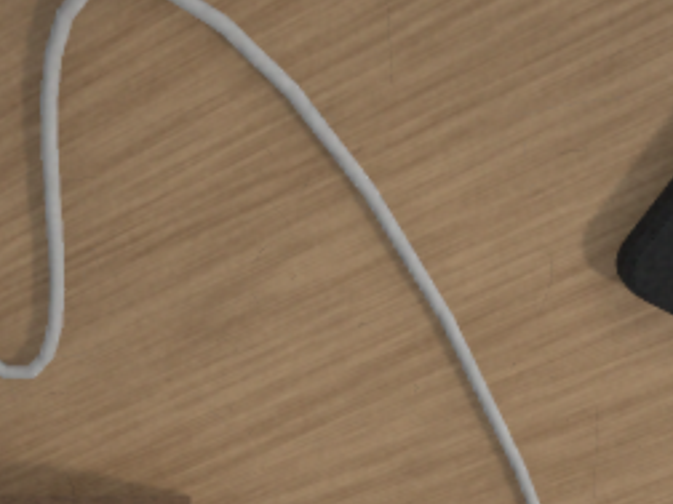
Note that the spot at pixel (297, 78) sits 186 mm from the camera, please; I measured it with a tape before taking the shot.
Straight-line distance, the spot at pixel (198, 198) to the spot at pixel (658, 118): 109 mm.
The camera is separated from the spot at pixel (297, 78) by 186 mm.
